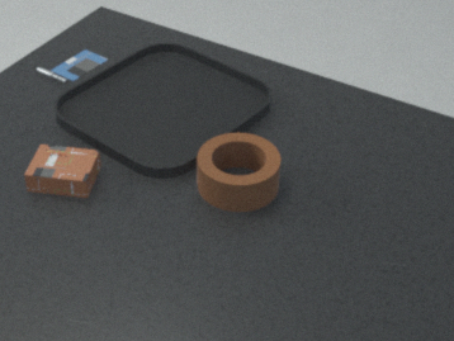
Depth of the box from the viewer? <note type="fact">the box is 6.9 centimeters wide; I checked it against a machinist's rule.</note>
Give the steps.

Actual size: about 6.9 cm (as stated)
Endpoints: (29, 167), (97, 174)
Size in pixels = sqrt((97 - 29)^2 + (174 - 167)^2) = 68 px
Focal length: about 800 px
Distance from the camera = focal length * actual size / size in pixels = 800 * 6.9 / 68 = 81.2 cm
